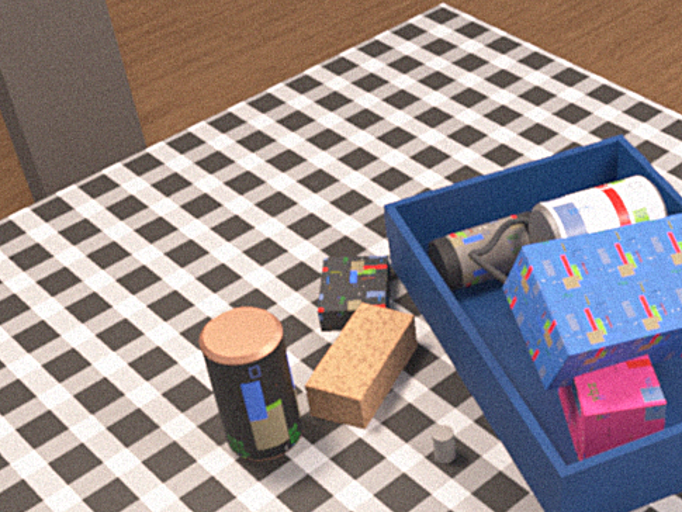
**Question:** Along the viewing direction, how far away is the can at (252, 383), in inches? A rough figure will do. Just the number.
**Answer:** 38

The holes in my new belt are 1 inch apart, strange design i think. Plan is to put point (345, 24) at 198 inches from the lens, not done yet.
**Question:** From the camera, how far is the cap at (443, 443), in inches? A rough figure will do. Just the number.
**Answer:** 38

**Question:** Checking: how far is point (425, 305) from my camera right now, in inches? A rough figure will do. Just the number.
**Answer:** 44

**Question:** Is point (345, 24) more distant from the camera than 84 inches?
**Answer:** yes

